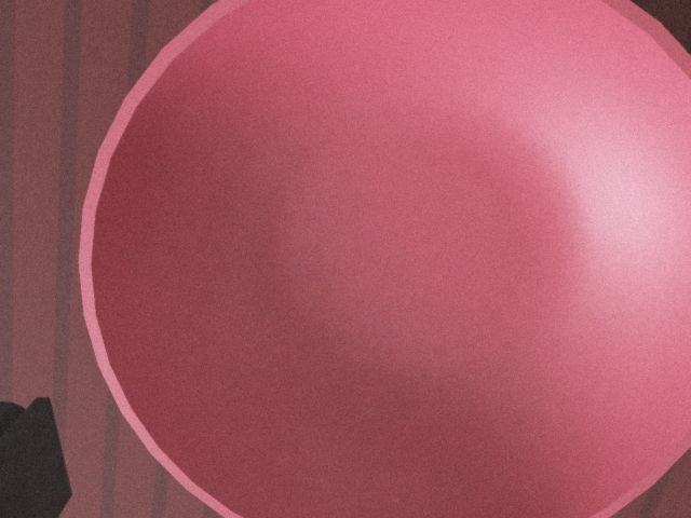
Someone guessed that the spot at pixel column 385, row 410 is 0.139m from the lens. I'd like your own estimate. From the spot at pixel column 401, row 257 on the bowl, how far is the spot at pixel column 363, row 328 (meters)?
0.025
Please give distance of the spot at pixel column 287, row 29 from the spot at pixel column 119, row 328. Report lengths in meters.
0.085
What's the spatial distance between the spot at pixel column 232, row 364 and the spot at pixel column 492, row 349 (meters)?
0.077
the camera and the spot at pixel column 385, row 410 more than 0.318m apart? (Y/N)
N
